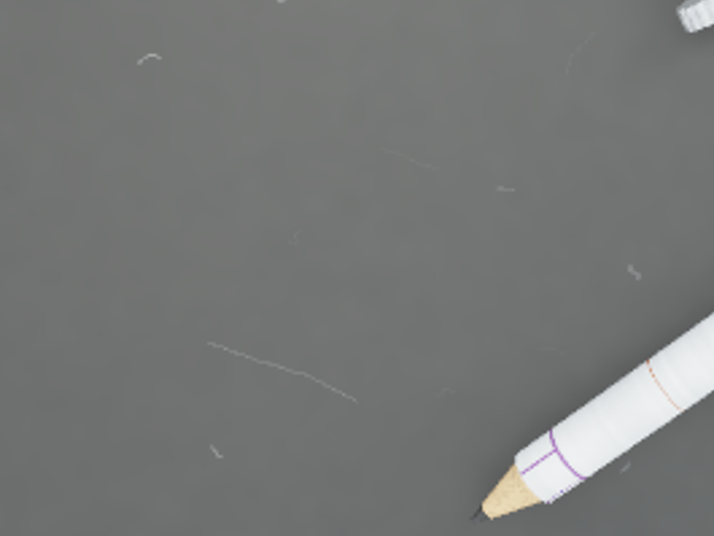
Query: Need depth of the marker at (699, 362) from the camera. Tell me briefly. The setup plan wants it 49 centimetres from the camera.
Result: Seen from the camera, the marker at (699, 362) lies at a depth of 18.4 centimetres.
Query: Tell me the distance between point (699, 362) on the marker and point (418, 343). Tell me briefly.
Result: Going straight from point (699, 362) on the marker to point (418, 343) covers 5.2 centimetres.
